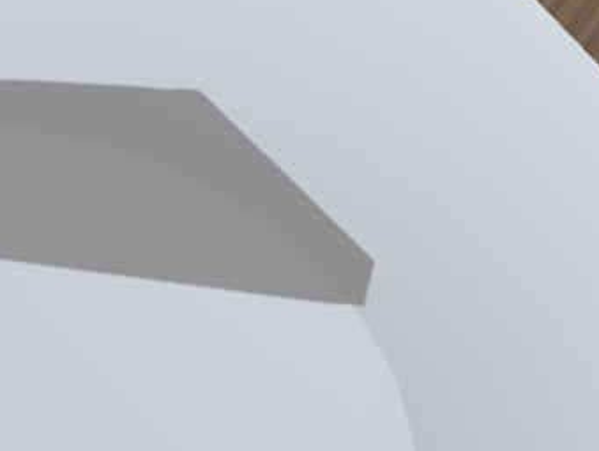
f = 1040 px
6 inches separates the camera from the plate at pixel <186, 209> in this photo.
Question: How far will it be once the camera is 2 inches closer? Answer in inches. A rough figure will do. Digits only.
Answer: 4

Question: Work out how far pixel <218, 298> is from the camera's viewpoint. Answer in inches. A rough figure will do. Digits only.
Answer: 6

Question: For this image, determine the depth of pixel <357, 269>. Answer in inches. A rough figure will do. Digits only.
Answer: 6

